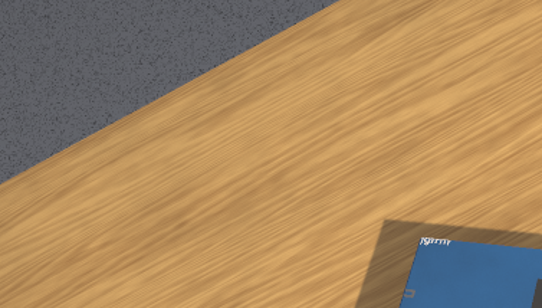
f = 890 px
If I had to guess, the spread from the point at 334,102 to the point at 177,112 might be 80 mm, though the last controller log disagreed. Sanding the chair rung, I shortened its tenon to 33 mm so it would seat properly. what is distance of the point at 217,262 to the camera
Roughly 579 mm.

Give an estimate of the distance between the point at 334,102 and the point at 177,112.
Roughly 127 mm.

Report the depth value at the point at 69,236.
Roughly 640 mm.

